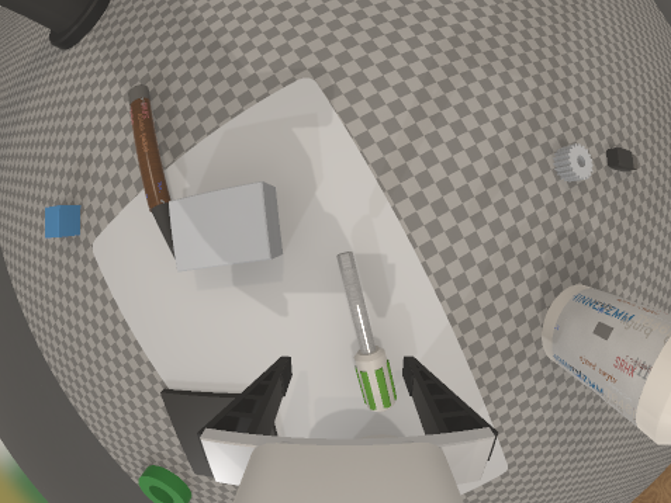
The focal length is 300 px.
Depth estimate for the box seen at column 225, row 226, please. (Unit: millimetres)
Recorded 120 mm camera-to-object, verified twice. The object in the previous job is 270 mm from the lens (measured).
120 mm
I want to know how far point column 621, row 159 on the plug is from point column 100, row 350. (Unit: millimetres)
367 mm
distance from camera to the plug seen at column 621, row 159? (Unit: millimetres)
116 mm
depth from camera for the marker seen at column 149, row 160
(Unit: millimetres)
131 mm
